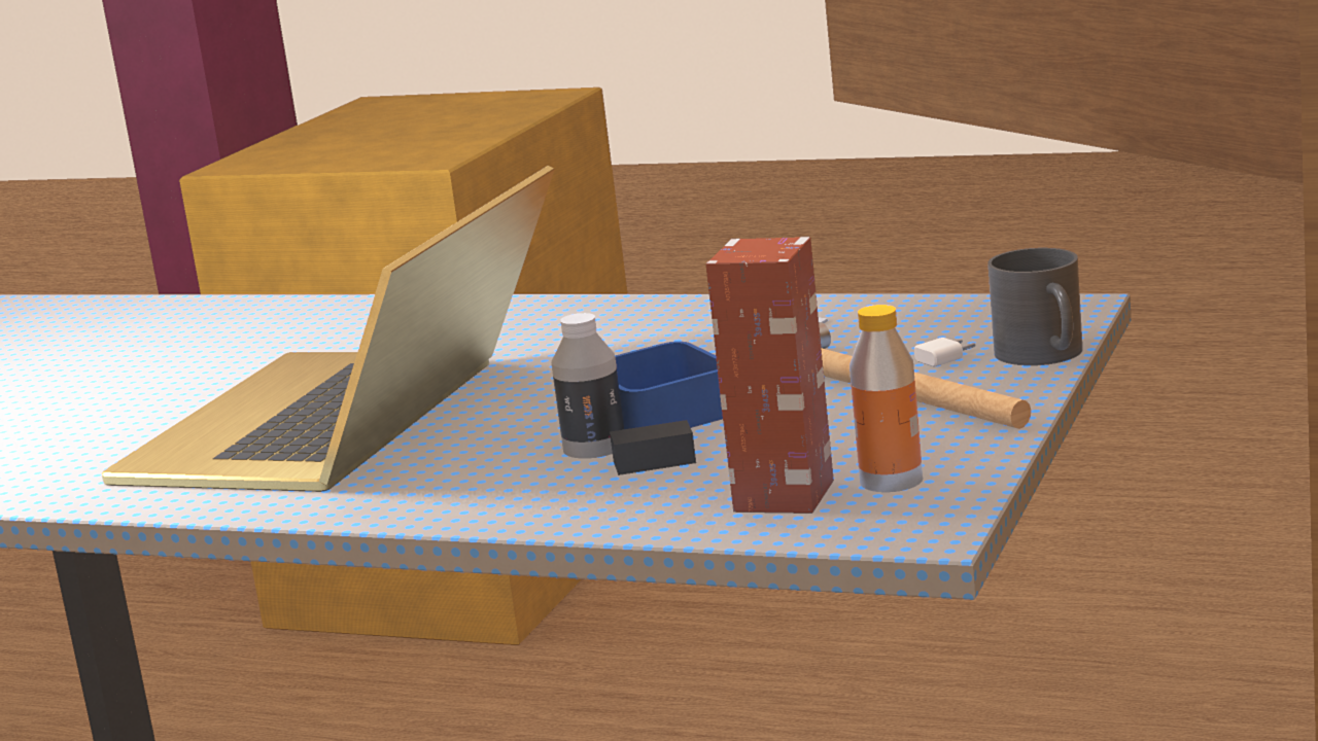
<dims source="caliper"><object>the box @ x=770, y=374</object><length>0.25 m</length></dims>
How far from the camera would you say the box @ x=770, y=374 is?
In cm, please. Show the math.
Real size ≈ 25.0 cm (from the question)
Opposite edges: (757, 238), (783, 513)
Size in pixels = √((783 - 757)² + (513 - 238)²) = 276 px
Focal length ≈ 2160 px
Depth = focal length × real size / size in pixels = 2160 × 25.0 / 276 = 195.7 cm
